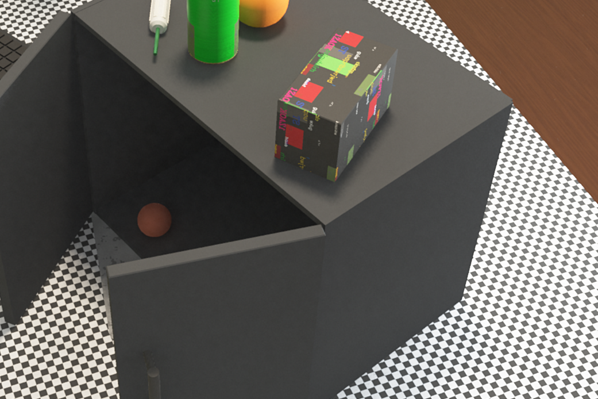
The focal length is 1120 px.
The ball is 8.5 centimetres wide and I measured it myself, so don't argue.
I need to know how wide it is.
8.5 centimetres
